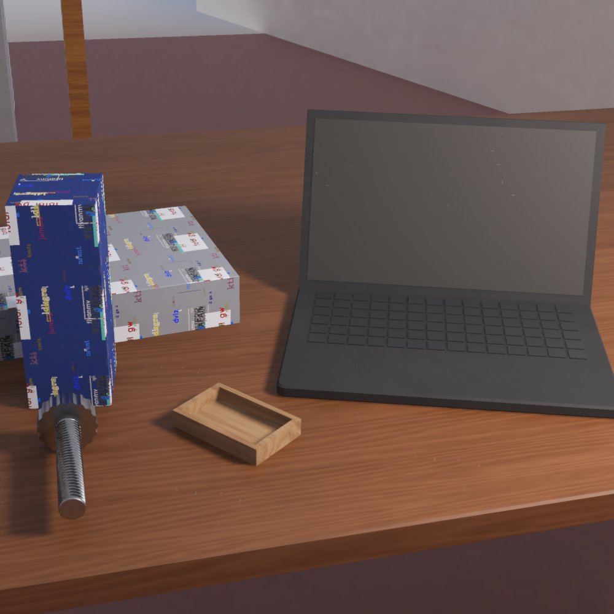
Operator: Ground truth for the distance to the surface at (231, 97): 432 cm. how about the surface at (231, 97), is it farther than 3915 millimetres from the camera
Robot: yes
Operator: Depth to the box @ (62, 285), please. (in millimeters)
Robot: about 835 millimetres
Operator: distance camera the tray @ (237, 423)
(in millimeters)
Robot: about 867 millimetres
